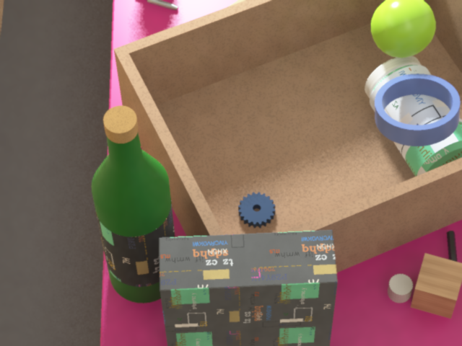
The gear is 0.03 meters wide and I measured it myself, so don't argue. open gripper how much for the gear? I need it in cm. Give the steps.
Real size = 3.0 cm (given)
There's nothing to calculate: the width is 3.0 cm.
